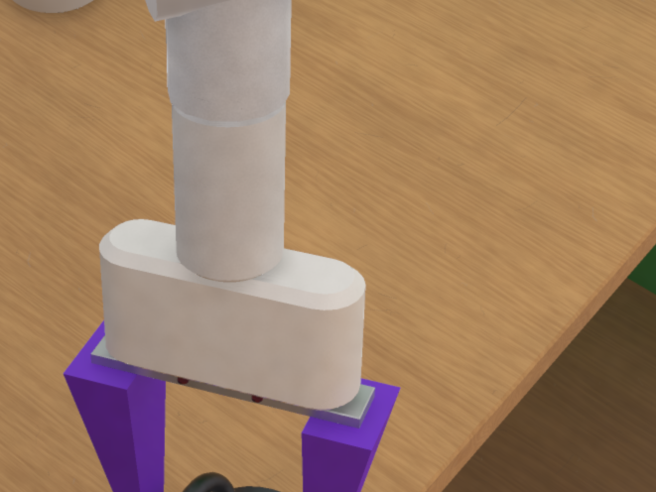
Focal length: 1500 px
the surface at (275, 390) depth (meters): 0.622
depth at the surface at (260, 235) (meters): 0.588
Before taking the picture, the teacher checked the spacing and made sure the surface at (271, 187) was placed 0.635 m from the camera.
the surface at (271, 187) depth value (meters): 0.635
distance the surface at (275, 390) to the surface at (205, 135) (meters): 0.134
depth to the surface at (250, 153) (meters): 0.618
